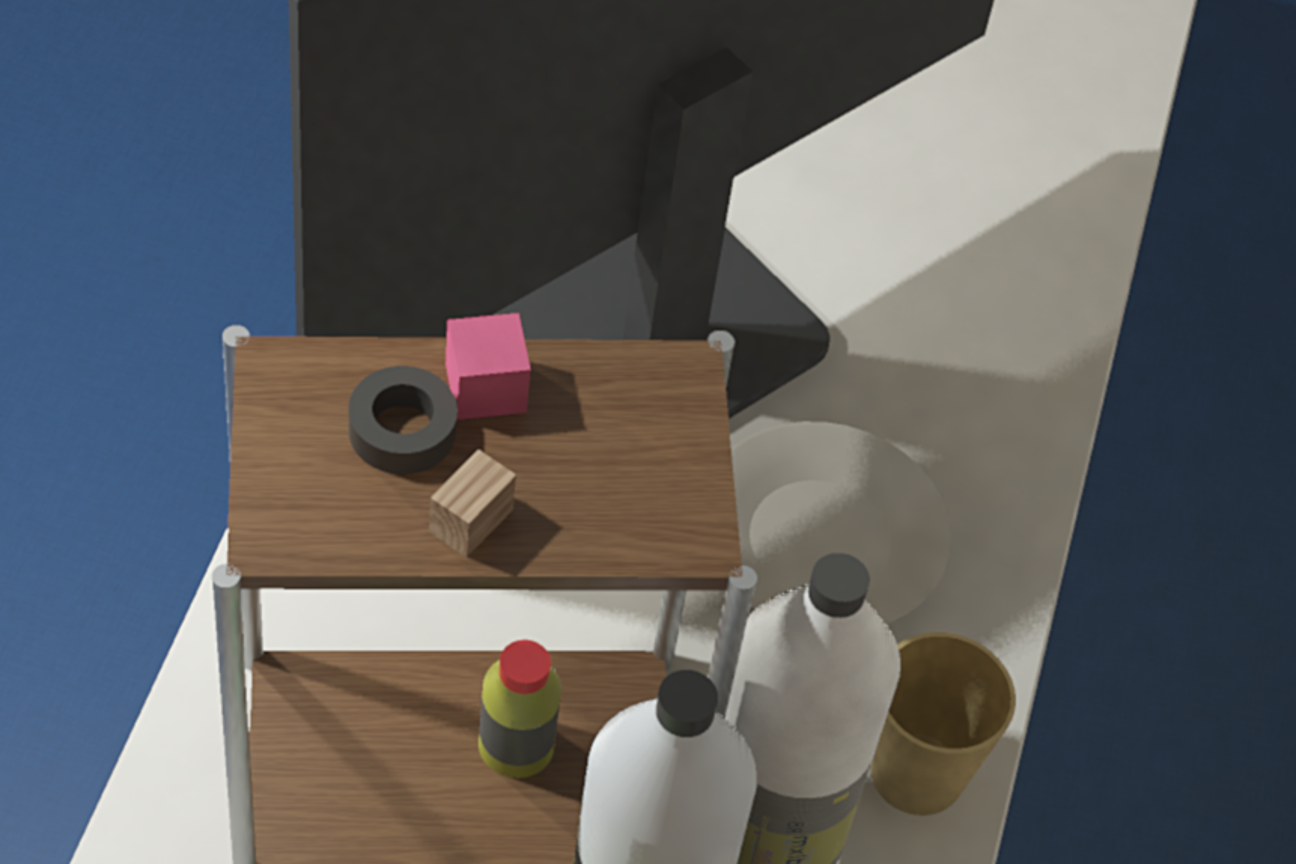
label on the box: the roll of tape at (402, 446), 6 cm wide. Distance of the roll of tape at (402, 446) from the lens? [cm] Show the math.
Physical size ≈ 6.0 cm (from the question)
Edges: (348, 419), (456, 419)
Size in the image = 456 − 348 = 108 px
Focal length ≈ 2680 px
Distance = focal length × physical size / size in the image = 2680 × 6.0 / 108 = 148.9 cm
